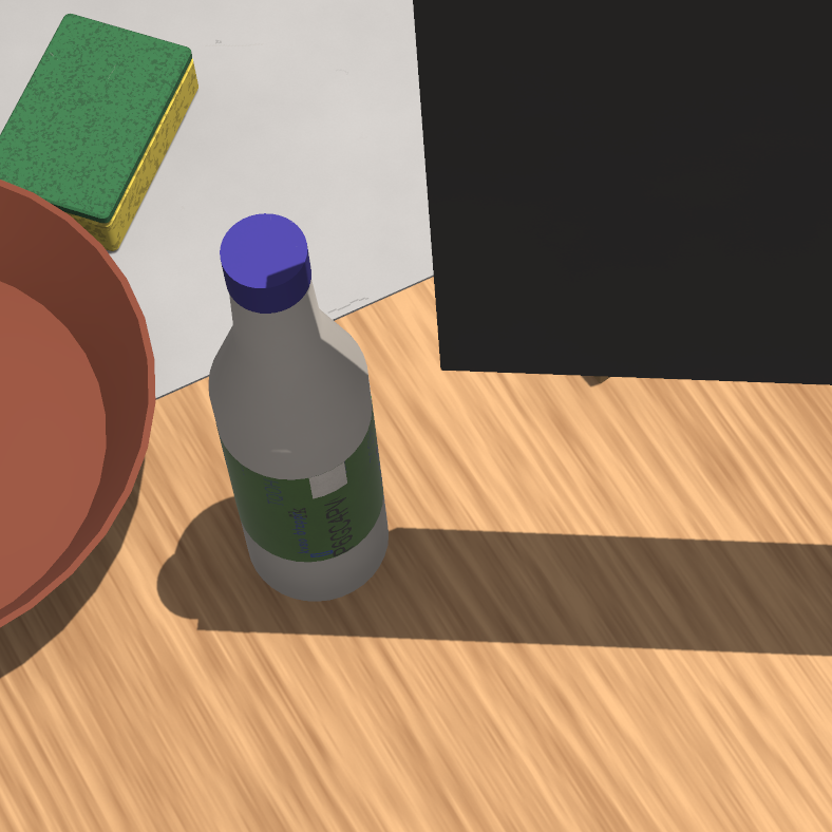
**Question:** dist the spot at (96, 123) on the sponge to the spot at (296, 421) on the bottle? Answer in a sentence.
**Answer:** A straight line from the spot at (96, 123) on the sponge to the spot at (296, 421) on the bottle would be 0.269 m long.

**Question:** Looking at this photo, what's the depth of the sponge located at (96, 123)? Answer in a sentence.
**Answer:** The range from the camera to the sponge located at (96, 123) is 1.109 m.

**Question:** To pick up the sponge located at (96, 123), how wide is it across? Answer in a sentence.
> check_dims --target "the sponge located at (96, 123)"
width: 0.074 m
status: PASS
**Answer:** The true width of the sponge located at (96, 123) is 0.074 m.

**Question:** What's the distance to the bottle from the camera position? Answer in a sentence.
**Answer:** Seen from the camera, the bottle lies at a depth of 0.963 m.

